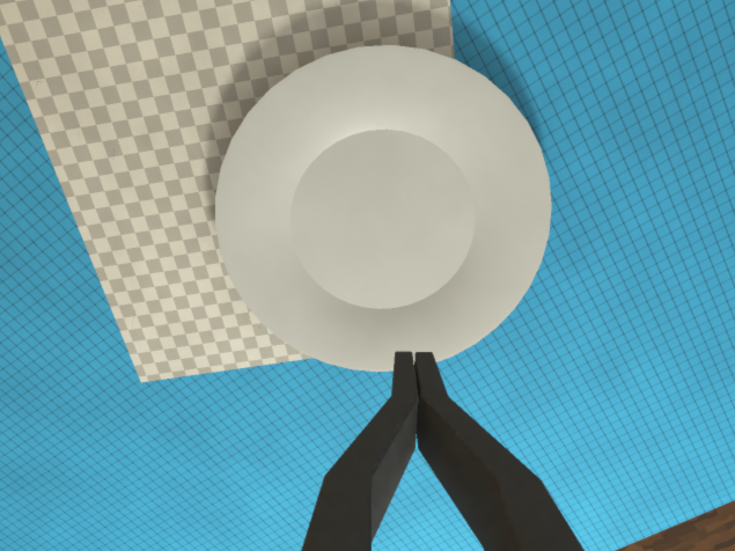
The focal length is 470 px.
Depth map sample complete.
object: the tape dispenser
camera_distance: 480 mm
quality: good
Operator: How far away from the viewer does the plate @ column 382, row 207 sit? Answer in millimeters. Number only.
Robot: 305
